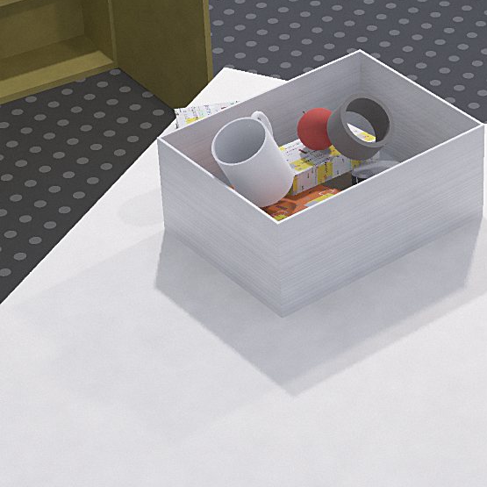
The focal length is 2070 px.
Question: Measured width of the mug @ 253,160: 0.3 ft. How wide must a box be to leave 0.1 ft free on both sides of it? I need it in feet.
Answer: 0.5 ft

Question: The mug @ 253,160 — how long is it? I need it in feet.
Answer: roughly 0.5 ft

